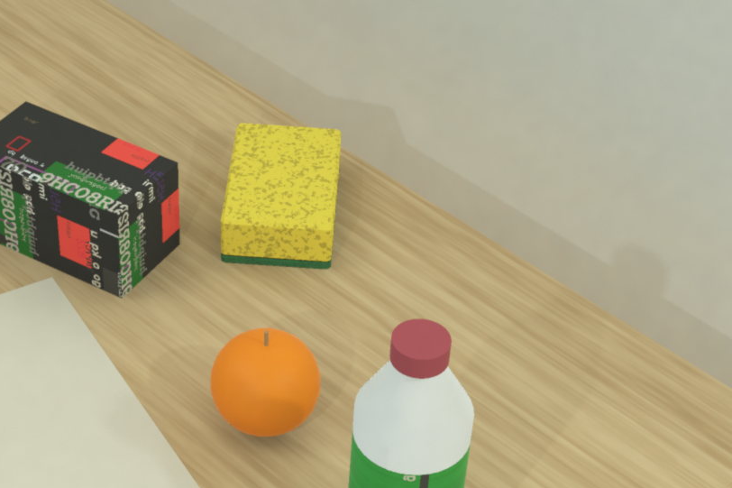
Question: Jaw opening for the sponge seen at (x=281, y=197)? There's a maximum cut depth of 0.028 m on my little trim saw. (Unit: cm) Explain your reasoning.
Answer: Distance from the camera ≈ 111.8 cm
Endpoints: (225, 192), (336, 199)
Apparent size = √((336 − 225)² + (199 − 192)²) = 111 px
Focal length ≈ 1670 px
True size = distance from the camera × apparent size ÷ focal length = 111.8 × 111 ÷ 1670 = 7.4 cm
